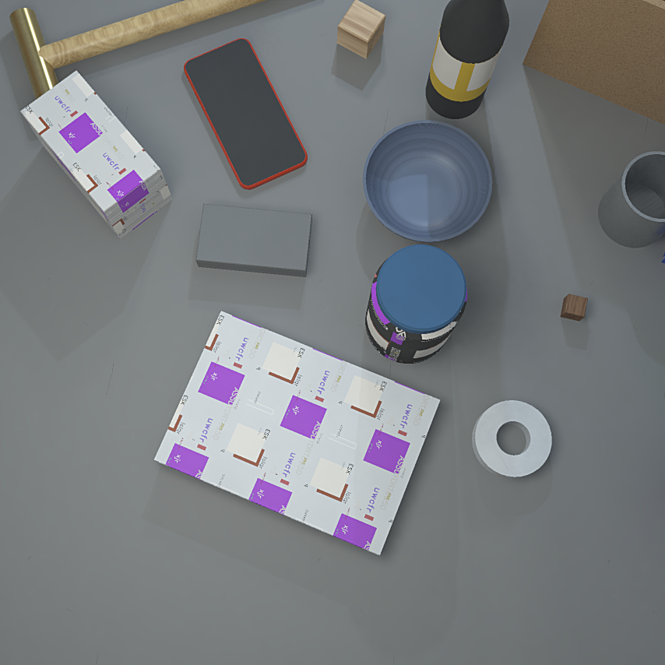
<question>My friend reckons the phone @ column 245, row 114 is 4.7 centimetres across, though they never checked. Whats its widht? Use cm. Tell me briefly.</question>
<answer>Something like 7.4 centimetres.</answer>
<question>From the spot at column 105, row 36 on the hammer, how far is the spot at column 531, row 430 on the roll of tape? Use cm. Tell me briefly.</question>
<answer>I get 58 centimetres.</answer>
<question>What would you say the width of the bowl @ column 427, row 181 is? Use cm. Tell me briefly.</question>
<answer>Maybe 12.4 centimetres.</answer>
